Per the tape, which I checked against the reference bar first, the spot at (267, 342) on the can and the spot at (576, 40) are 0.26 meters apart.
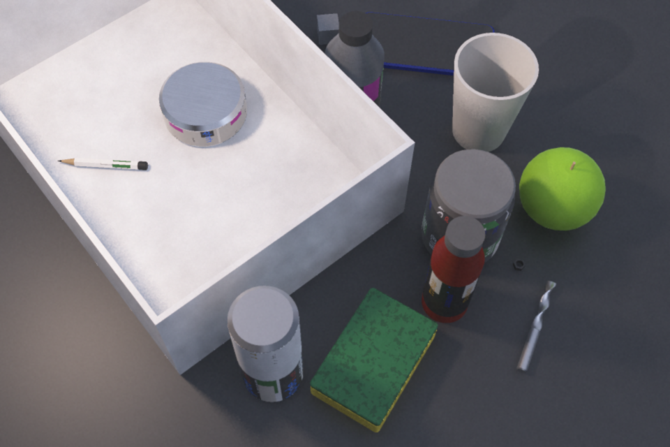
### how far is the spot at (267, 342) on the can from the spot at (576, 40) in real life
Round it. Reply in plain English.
Straight line: 0.26 meters.

